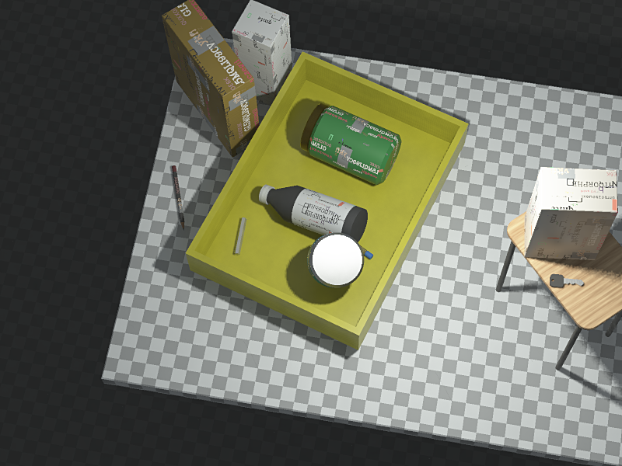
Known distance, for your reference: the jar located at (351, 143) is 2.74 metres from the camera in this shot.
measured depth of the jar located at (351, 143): 2.74 metres
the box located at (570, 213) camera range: 2.24 metres
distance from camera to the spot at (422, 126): 2.85 metres
